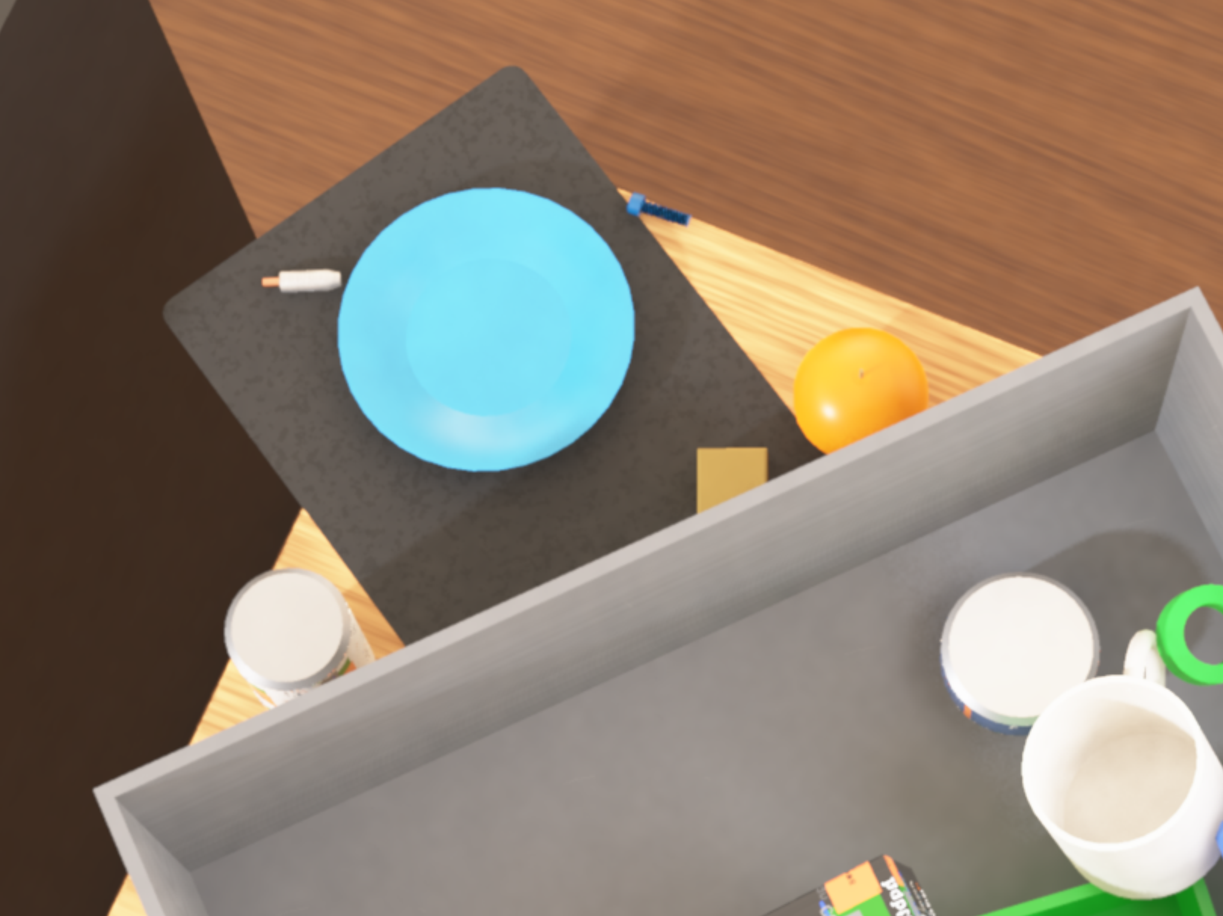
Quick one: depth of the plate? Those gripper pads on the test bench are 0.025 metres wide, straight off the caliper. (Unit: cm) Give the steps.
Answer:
Real span ≈ 16.5 cm
Endpoints: (338, 329), (633, 329)
Span in the image = 633 - 338 = 295 px
Focal length ≈ 3690 px
Distance = focal length × real span / span in the image = 3690 × 16.5 / 295 = 206.4 cm
